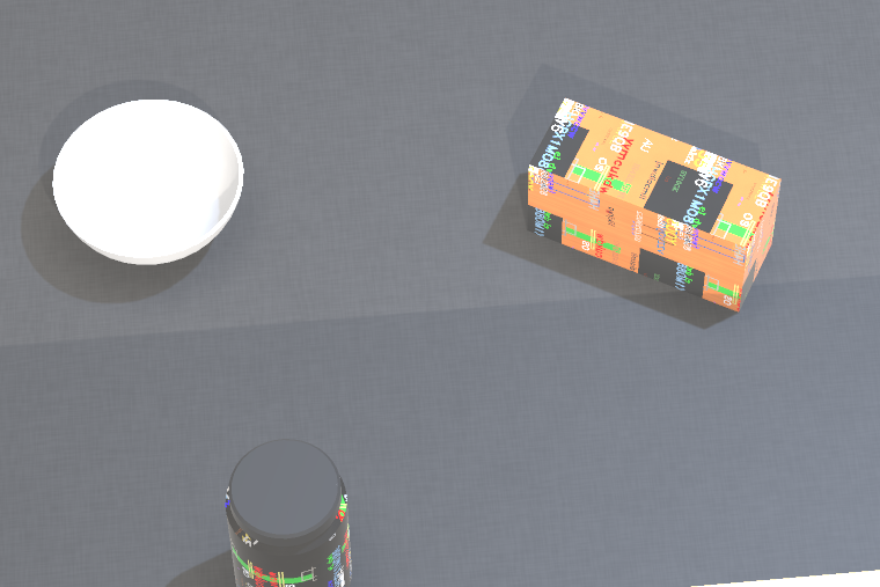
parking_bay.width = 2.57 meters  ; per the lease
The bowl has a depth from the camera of 2.33 meters.
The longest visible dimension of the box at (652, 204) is 0.18 meters.
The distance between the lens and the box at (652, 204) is 2.23 meters.
